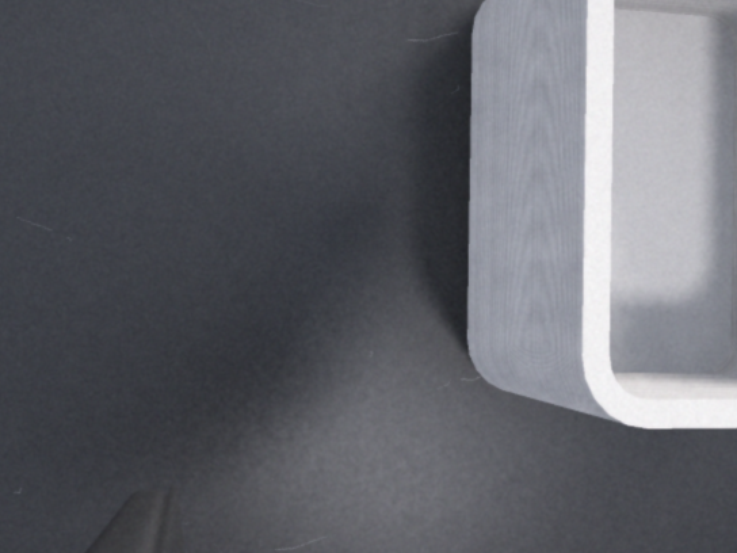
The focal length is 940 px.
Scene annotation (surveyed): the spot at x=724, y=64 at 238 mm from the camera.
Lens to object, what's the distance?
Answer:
238 mm
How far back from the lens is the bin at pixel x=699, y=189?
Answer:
about 236 mm
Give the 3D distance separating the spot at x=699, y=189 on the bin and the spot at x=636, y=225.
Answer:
about 19 mm
